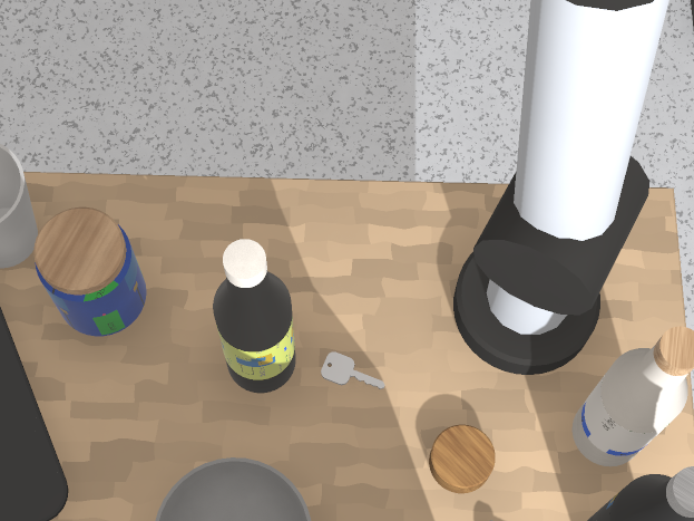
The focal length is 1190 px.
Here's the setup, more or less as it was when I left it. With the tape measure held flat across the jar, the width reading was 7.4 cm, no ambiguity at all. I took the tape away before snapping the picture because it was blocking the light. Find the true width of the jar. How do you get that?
Physical size ≈ 7.4 cm, as given
No estimate is needed, so the answer is 7.4 cm.
